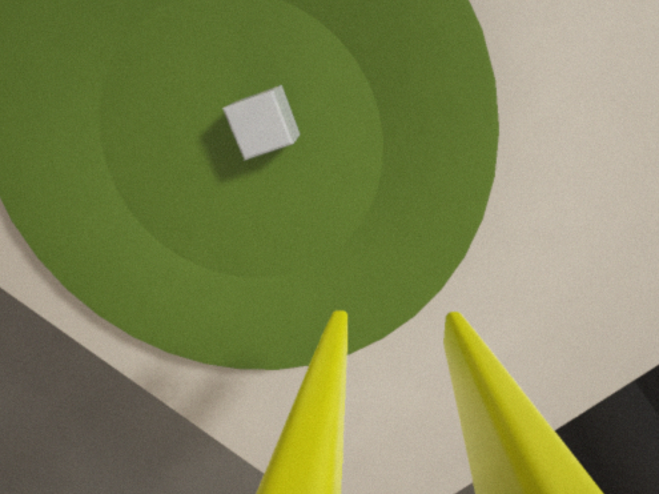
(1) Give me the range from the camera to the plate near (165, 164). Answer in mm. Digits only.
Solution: 245
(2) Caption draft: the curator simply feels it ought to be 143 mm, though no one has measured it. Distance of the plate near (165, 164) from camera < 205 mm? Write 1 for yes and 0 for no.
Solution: 0
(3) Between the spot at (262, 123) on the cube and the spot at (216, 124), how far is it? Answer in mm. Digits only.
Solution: 35
